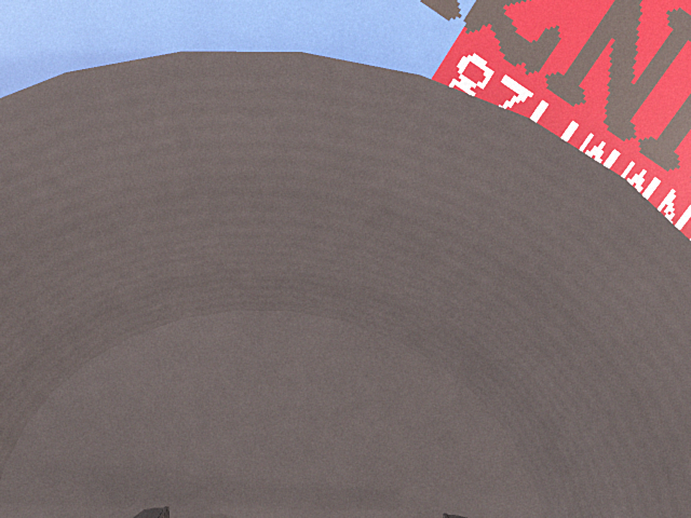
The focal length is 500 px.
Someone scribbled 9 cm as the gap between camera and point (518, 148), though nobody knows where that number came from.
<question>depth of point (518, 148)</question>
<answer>about 8 cm</answer>
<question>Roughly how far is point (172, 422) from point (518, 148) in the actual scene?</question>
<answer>about 9 cm</answer>
